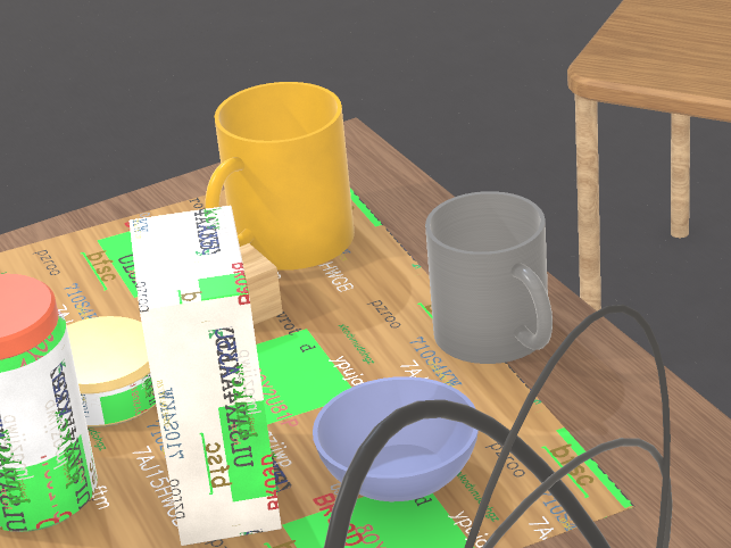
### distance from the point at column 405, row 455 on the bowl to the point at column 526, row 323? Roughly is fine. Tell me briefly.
Around 14 centimeters.

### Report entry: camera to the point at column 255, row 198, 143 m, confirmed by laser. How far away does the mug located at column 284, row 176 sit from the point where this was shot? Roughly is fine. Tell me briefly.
About 141 centimeters from the camera.

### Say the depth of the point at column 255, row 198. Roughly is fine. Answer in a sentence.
143 m can't be right. It looks like about 143 centimeters.

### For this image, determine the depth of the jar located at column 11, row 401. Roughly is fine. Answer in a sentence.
The jar located at column 11, row 401 sits about 117 centimeters away.

